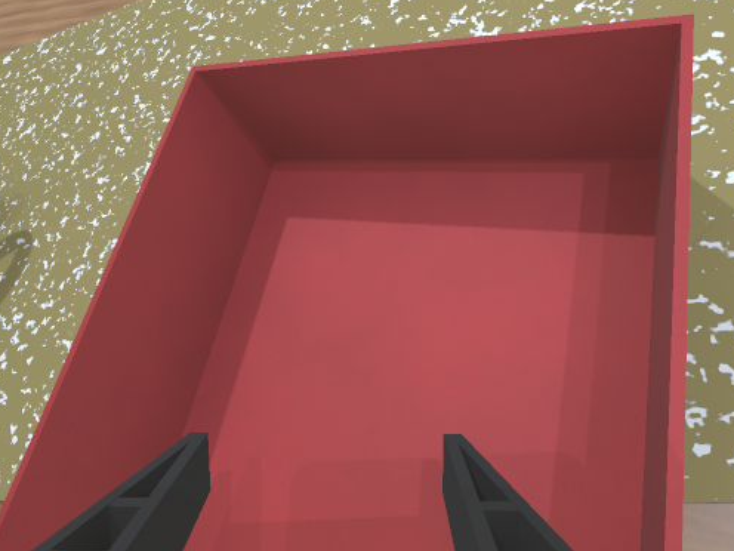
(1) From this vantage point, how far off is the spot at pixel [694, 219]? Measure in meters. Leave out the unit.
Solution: 0.148
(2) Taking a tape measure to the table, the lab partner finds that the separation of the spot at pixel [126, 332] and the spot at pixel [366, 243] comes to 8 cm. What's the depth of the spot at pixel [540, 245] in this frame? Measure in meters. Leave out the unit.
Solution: 0.162
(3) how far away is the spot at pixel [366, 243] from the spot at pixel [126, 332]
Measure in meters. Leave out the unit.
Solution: 0.08
